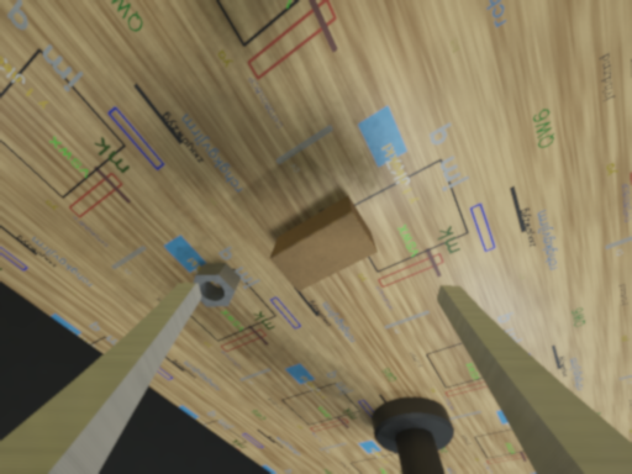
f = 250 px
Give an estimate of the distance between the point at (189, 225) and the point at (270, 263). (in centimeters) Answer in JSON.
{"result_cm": 7}
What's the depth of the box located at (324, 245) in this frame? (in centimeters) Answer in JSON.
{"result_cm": 15.9}
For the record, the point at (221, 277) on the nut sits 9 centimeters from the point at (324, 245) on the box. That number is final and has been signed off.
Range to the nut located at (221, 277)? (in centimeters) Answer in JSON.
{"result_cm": 19.3}
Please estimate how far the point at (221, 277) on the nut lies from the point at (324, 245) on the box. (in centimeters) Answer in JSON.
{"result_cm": 9}
